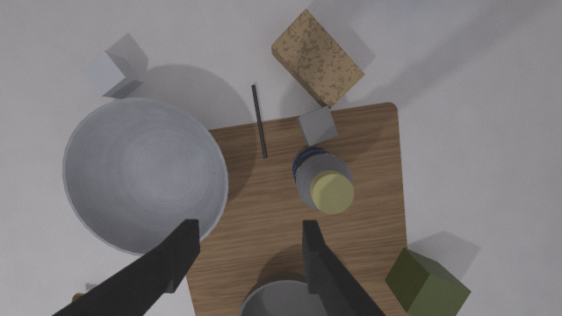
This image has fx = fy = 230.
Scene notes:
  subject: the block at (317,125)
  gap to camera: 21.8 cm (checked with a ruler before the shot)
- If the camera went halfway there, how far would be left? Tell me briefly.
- Going by the figure you gave, it's 10.9 cm.
